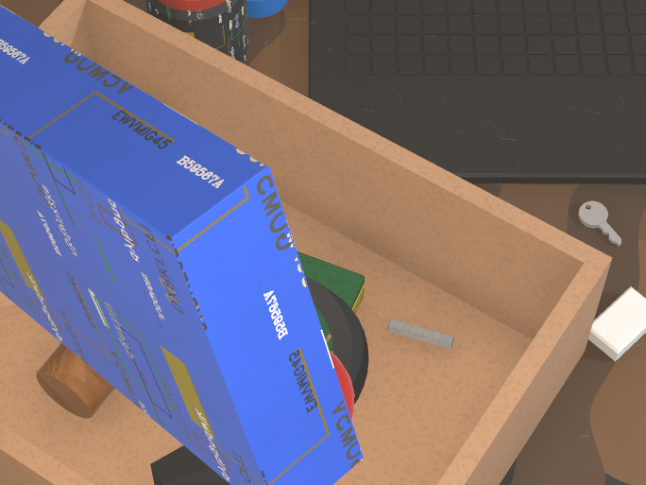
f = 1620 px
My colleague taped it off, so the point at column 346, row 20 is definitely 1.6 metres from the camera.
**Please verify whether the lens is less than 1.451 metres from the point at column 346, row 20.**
No.

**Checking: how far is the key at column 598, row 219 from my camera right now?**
1.492 metres.

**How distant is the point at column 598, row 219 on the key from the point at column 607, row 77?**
0.156 metres.

